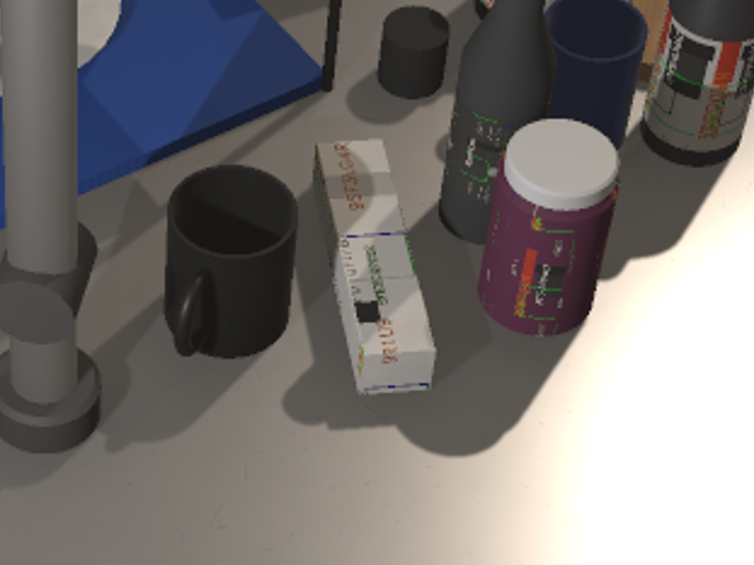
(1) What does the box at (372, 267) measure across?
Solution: 0.05 metres
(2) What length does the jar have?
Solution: 0.14 metres
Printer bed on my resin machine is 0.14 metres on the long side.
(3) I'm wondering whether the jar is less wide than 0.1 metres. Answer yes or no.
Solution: yes
